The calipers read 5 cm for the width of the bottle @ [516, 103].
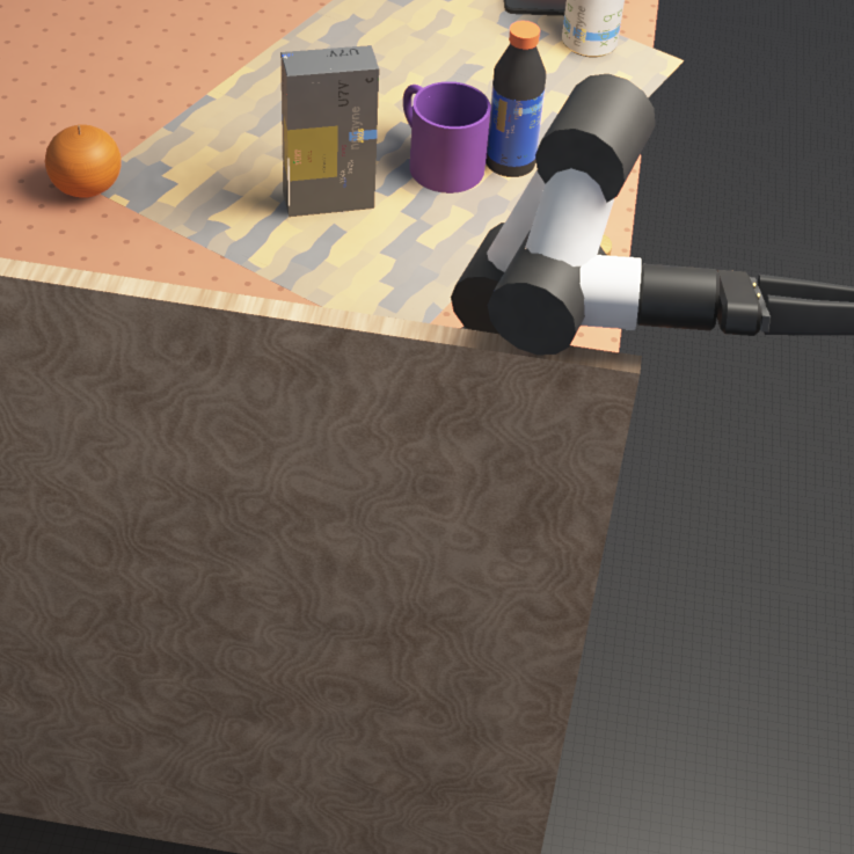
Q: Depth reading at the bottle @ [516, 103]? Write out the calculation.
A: Actual size ≈ 5.0 cm (as stated)
Edge pixels: (492, 96), (542, 102)
Size in pixels = √((542 − 492)² + (102 − 96)²) = 50 px
Focal length ≈ 1590 px
Distance = focal length × actual size / size in pixels = 1590 × 5.0 / 50 = 159.0 cm
